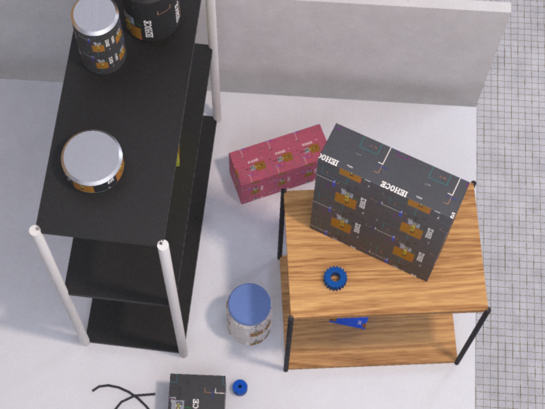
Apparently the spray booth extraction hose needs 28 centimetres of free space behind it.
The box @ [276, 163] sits 235 centimetres from the camera.
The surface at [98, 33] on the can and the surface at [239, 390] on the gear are 79 centimetres apart.
